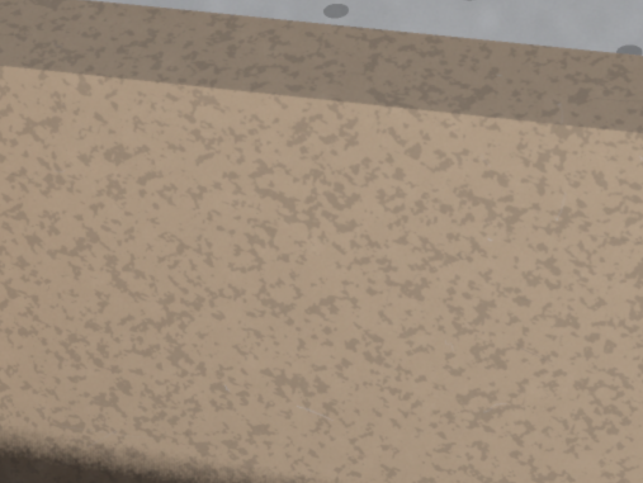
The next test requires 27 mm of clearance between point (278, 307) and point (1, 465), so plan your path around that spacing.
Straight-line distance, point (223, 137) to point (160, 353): 27 mm.
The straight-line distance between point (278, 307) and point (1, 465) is 38 mm.
